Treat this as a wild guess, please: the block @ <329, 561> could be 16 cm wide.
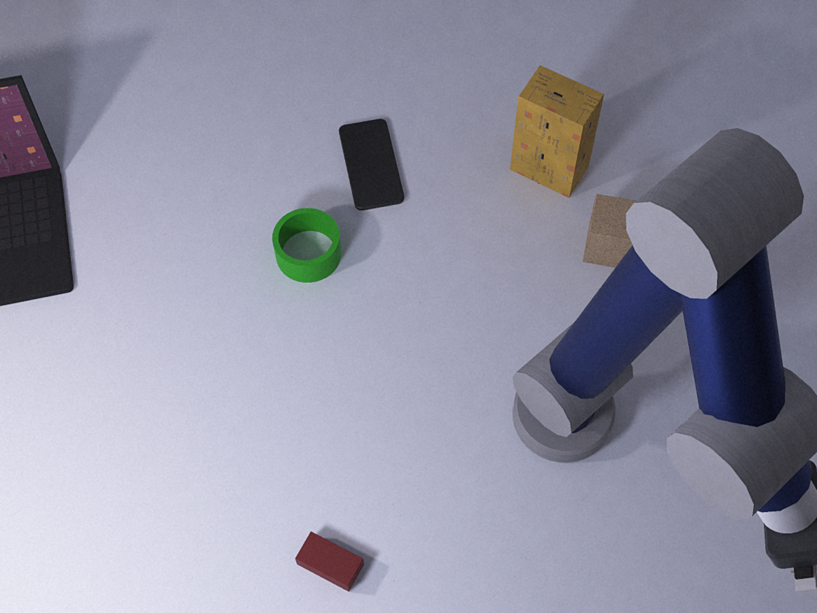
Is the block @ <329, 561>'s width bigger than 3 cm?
yep

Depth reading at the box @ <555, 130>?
about 163 cm

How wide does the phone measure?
about 7 cm

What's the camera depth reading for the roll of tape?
about 171 cm

